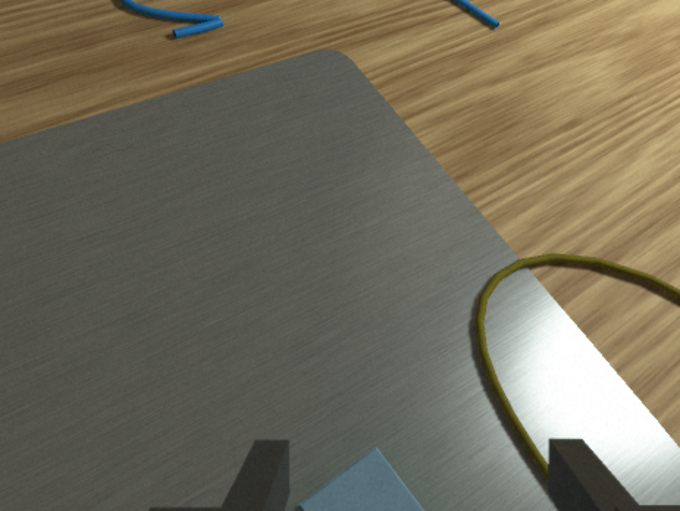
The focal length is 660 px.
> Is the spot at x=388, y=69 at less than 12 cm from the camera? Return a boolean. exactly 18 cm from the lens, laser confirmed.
False
